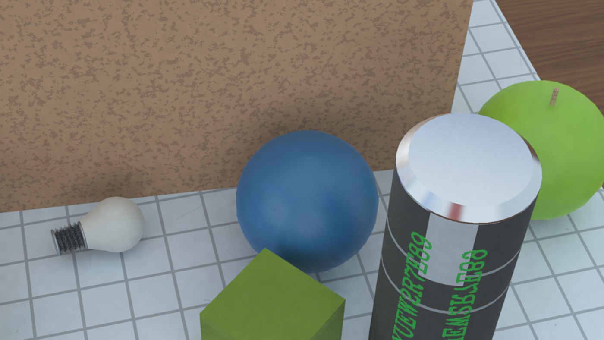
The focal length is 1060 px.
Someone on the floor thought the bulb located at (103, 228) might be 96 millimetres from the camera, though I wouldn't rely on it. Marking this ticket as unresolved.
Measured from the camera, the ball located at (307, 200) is 463 millimetres away.
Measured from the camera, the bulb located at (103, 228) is 496 millimetres away.
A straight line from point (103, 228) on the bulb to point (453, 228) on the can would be 192 millimetres long.
